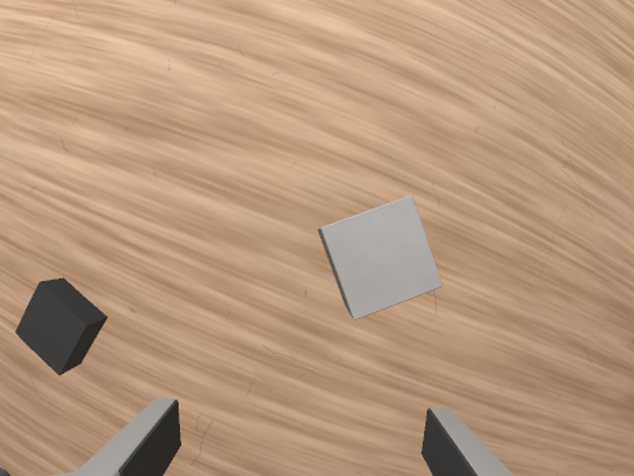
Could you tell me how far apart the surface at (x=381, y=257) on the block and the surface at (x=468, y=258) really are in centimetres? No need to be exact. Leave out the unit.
8

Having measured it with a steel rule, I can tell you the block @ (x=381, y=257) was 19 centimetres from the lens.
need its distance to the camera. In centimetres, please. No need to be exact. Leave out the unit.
19

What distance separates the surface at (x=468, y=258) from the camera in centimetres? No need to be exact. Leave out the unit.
24

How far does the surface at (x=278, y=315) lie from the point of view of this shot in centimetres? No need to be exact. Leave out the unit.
23

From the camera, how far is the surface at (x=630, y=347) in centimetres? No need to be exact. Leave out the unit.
24

